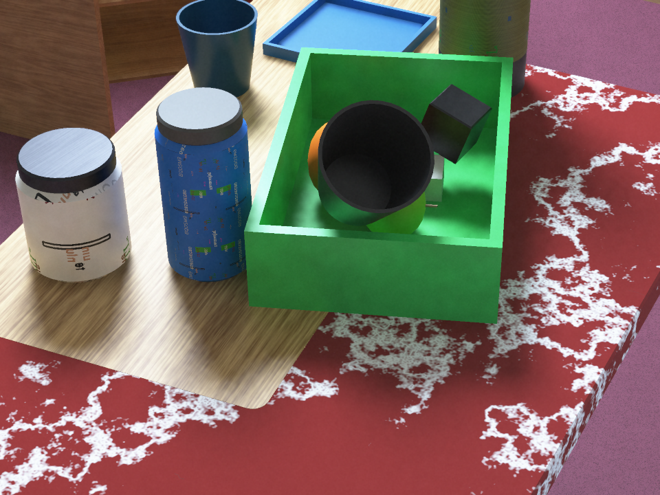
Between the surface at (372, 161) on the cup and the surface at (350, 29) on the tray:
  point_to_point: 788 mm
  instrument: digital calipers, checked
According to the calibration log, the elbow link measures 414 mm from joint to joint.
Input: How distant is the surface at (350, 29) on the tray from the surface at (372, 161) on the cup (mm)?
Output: 788
